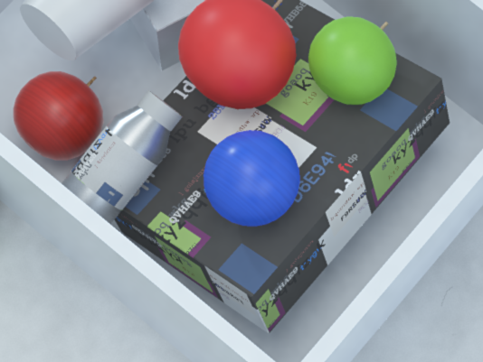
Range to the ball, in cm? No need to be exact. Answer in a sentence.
I'd say 99 centimeters.
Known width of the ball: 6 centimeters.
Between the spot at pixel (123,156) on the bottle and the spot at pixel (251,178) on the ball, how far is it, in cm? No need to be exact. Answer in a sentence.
It comes to 9 centimeters.
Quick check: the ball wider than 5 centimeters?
yes
